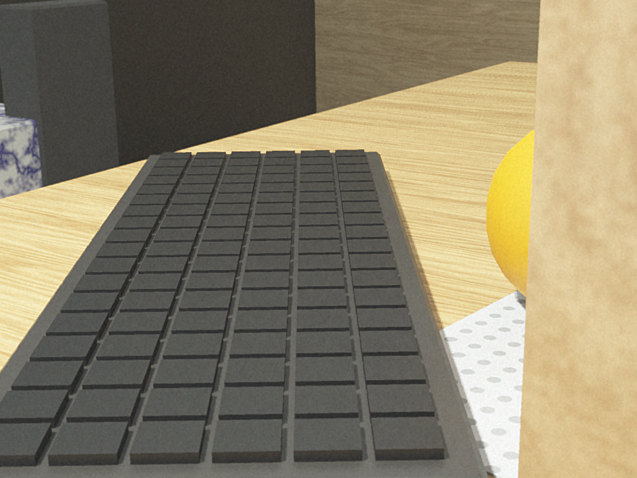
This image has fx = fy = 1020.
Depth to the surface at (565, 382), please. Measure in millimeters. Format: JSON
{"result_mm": 203}

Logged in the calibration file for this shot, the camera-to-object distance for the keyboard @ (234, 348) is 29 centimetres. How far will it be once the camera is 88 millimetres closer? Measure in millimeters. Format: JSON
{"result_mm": 202}

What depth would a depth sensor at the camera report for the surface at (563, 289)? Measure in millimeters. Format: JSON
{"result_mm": 196}

